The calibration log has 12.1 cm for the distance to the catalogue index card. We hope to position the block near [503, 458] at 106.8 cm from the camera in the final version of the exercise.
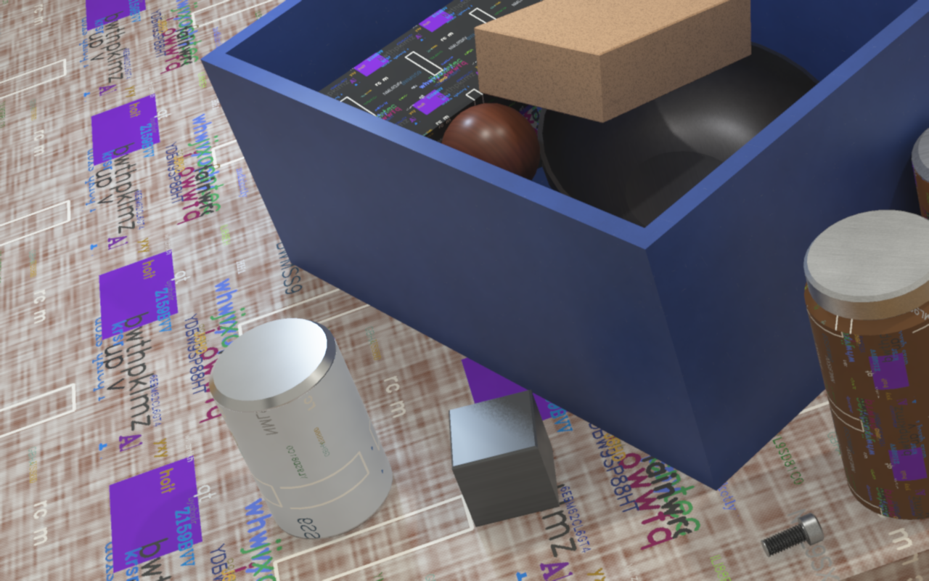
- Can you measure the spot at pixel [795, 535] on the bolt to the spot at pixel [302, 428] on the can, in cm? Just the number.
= 26.8
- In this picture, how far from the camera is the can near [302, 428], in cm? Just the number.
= 101.5
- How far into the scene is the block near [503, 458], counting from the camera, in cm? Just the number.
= 101
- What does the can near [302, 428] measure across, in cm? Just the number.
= 7.2
